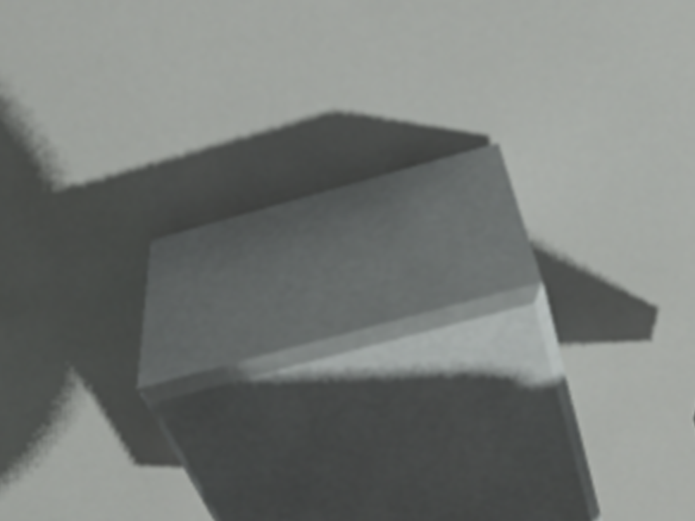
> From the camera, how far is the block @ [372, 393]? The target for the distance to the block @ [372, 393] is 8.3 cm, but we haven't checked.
9.6 cm.
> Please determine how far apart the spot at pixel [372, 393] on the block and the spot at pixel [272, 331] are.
1 cm.
